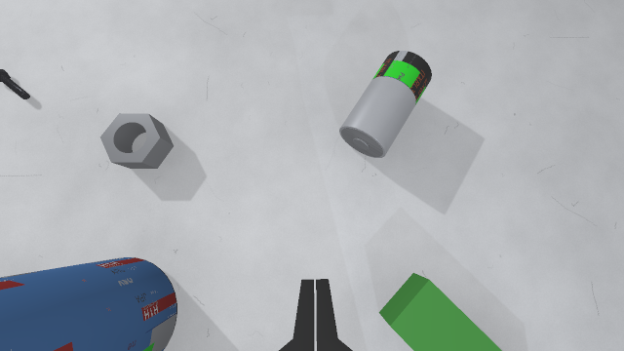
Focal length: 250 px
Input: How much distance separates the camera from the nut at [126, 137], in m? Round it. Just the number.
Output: 0.17
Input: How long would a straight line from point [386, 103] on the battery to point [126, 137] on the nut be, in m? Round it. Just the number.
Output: 0.17
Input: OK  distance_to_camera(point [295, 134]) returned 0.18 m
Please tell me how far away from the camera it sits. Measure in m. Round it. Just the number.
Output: 0.18
